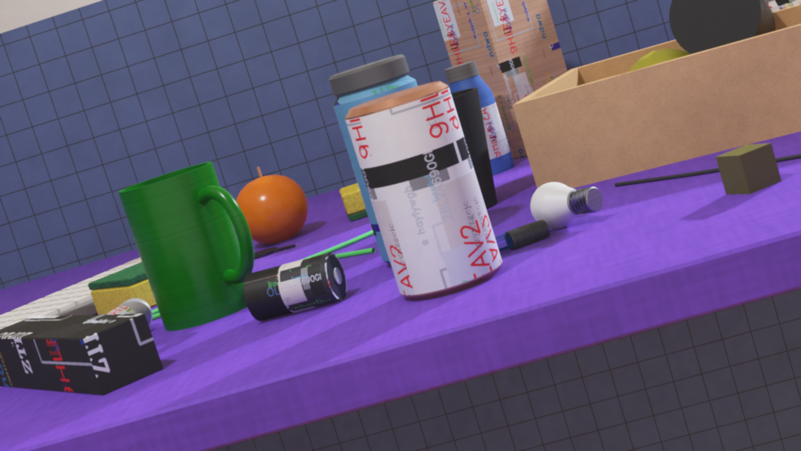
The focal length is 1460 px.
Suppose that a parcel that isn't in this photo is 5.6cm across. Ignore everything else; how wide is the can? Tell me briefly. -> Width-wise, the can comes in at 6.4cm.
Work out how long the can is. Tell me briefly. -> Along its longest axis, the can measures 12.4cm.
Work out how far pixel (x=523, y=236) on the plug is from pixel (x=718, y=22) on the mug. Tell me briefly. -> Pixel (x=523, y=236) on the plug and pixel (x=718, y=22) on the mug are 31.5cm apart.
